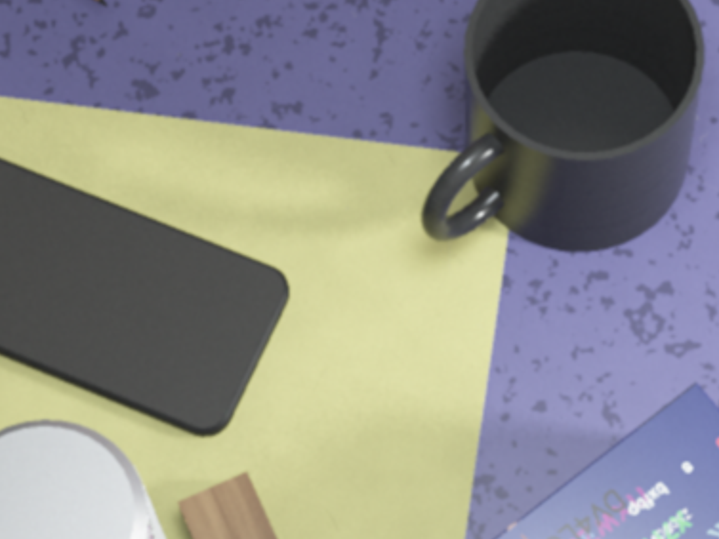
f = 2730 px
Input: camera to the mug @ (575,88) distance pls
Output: 111 centimeters.
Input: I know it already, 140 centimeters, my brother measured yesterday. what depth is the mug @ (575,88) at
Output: 140 centimeters.
